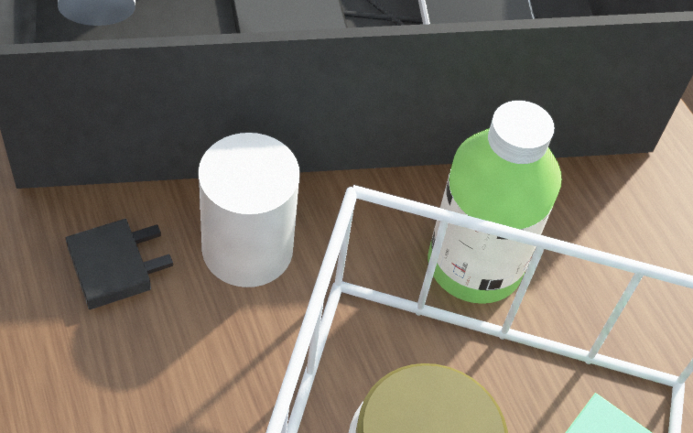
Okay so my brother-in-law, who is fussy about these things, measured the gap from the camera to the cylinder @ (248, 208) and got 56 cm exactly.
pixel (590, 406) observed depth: 49.8 cm.
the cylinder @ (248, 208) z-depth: 56 cm.
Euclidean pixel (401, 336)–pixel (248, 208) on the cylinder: 12 cm.
